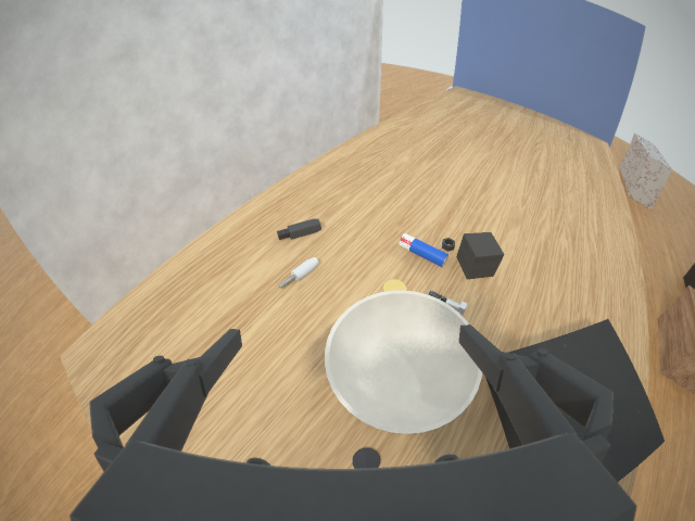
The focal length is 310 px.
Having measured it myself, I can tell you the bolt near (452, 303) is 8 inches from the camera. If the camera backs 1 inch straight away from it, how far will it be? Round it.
9 inches
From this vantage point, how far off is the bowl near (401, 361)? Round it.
7 inches
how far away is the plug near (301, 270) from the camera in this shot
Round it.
9 inches
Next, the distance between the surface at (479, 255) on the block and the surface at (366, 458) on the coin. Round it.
6 inches
